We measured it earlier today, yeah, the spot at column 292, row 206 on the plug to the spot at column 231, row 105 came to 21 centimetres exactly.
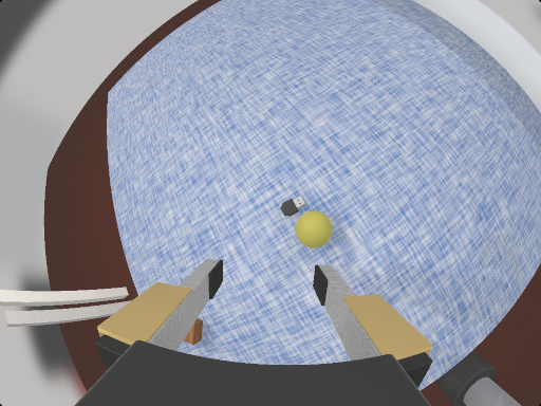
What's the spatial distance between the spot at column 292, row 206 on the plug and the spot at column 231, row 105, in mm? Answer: 210 millimeters
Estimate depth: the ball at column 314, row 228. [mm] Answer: 211 millimeters
